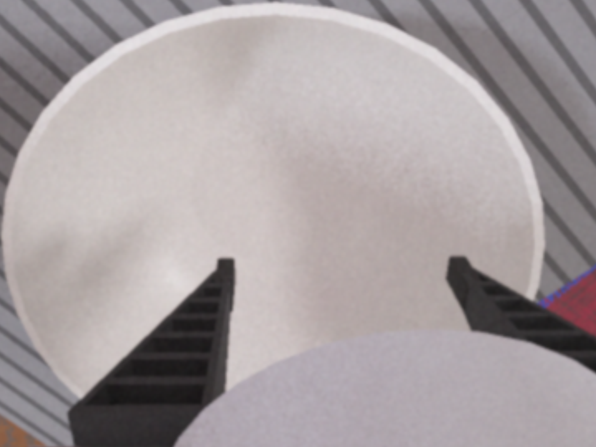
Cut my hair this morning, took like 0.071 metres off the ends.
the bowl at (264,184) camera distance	0.238 metres
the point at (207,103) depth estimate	0.214 metres
